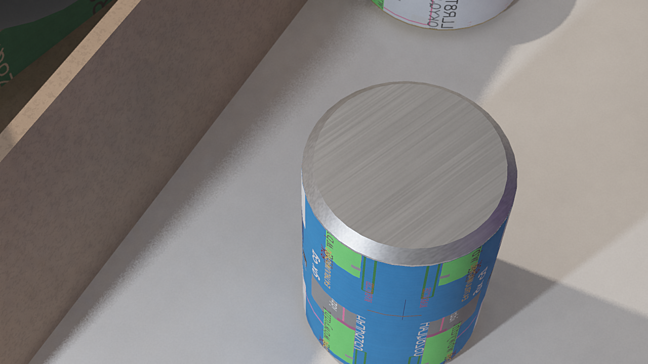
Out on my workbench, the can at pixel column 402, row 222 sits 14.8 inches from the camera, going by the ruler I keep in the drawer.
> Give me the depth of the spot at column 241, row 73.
20.9 inches
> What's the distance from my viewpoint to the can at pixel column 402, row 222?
14.8 inches
